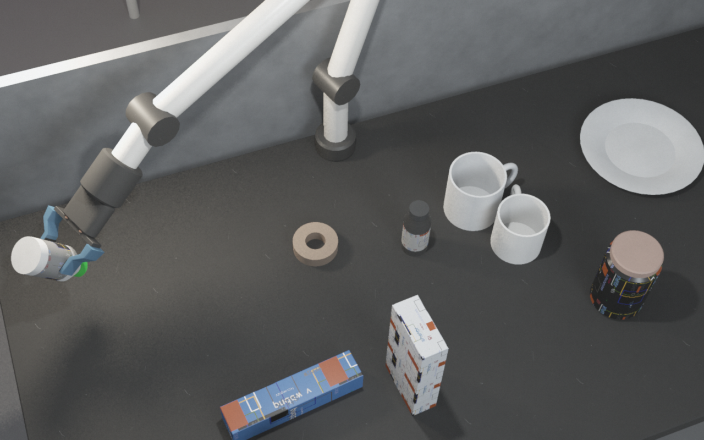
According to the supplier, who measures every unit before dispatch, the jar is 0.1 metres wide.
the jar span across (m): 0.1
